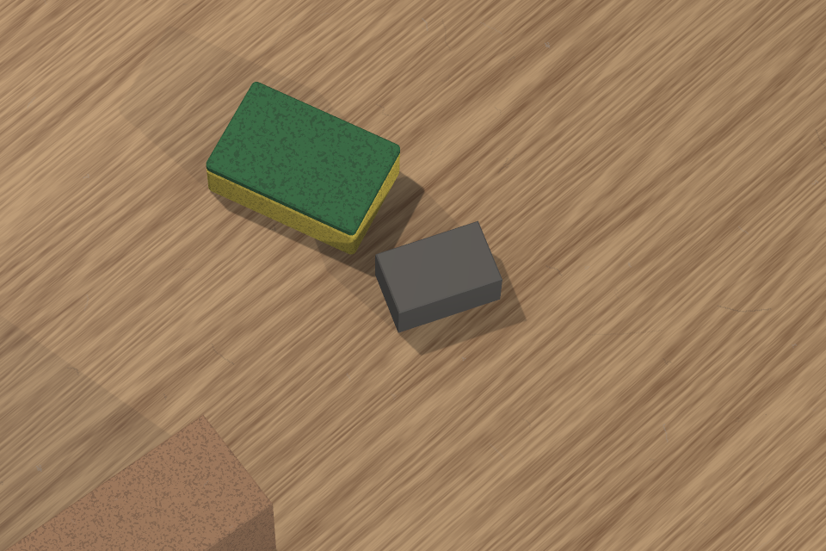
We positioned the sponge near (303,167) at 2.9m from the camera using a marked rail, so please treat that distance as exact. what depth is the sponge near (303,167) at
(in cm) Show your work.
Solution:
Depth ≈ 290.0 cm (from the question)
No estimate is needed, so the answer is 290.0 cm.
